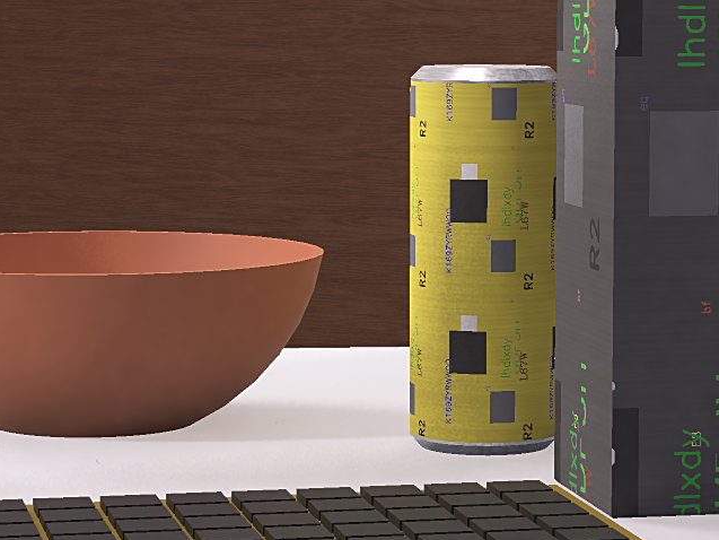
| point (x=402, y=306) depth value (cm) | 490.6 |
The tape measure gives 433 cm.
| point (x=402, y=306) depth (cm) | 433 |
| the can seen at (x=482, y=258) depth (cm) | 88 |
